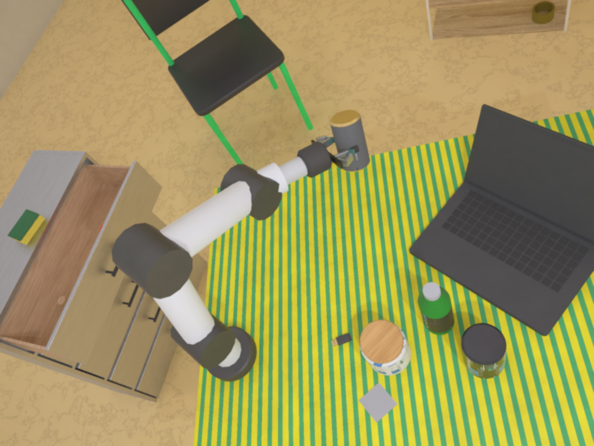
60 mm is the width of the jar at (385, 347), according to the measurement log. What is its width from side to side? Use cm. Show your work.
True size ~ 6.0 cm (from the question)
So the width is 6.0 cm.
